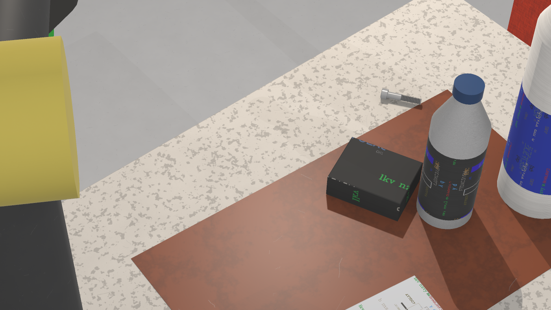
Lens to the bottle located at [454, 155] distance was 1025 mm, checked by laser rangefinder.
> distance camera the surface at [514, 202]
1111 mm
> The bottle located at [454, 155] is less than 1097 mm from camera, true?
Yes
